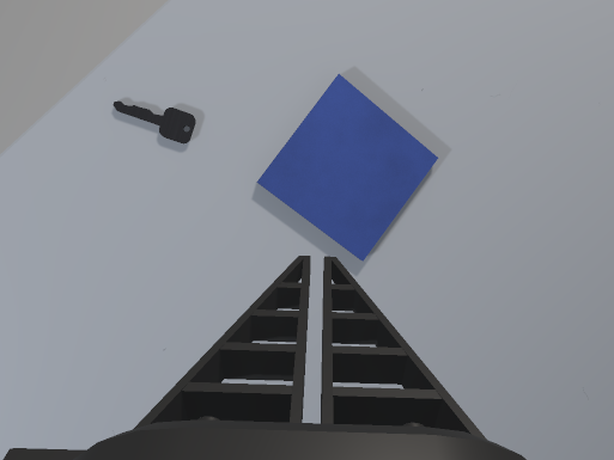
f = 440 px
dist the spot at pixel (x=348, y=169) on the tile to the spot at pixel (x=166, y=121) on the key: 12 centimeters.
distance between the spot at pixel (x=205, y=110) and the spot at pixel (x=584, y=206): 29 centimeters.
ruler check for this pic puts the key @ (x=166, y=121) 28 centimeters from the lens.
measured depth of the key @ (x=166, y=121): 28 centimeters.
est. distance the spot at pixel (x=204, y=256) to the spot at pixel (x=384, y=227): 12 centimeters.
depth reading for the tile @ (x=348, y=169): 30 centimeters.
